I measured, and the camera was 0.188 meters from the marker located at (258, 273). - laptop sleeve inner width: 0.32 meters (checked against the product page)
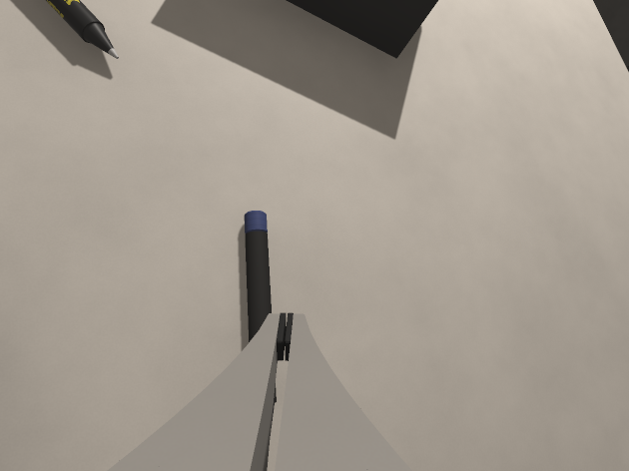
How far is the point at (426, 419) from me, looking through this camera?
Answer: 0.206 meters
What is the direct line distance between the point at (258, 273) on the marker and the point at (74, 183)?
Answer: 0.101 meters
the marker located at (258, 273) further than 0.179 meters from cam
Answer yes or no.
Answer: yes
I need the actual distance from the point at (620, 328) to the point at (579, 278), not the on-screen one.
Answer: 0.046 meters
